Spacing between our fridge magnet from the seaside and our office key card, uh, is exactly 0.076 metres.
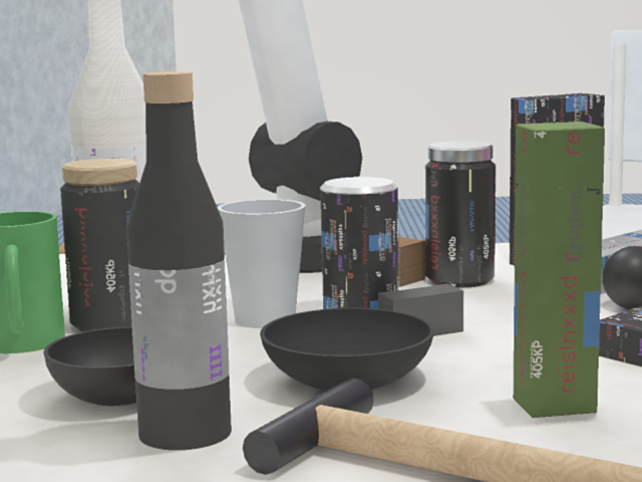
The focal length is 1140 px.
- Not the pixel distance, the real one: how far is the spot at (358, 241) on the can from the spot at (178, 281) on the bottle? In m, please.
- about 0.284 metres
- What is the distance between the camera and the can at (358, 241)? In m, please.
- about 0.947 metres
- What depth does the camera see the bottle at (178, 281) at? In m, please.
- about 0.69 metres
